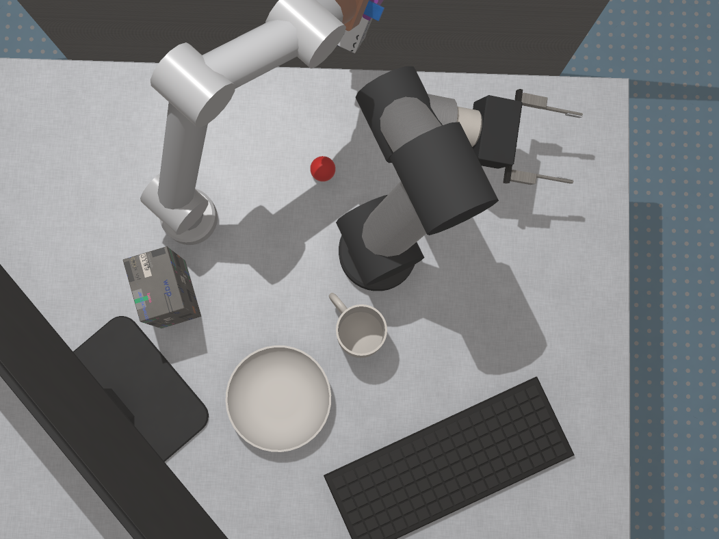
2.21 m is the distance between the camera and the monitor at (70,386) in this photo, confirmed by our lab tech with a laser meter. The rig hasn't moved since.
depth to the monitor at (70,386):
2.21 m.
